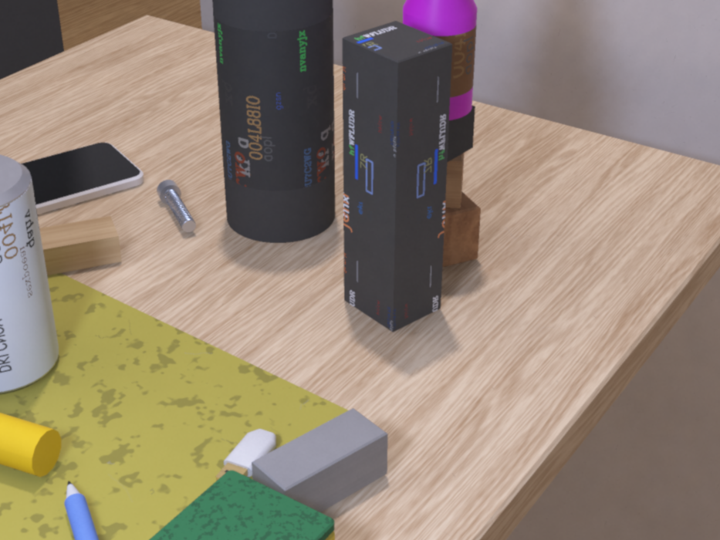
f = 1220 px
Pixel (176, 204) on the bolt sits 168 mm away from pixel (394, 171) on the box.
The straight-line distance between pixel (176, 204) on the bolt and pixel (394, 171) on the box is 168 mm.
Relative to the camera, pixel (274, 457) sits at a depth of 449 mm.
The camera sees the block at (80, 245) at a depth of 591 mm.
